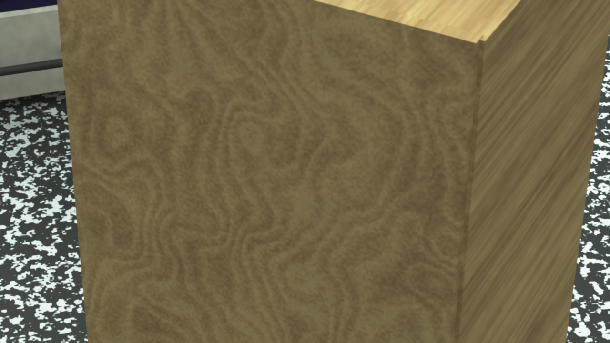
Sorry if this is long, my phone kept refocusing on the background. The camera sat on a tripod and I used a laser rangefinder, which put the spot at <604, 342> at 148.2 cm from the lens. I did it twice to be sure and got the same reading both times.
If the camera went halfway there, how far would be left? 74.1 cm
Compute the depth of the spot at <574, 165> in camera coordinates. approx. 114.4 cm
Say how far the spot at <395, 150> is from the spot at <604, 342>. approx. 61.9 cm
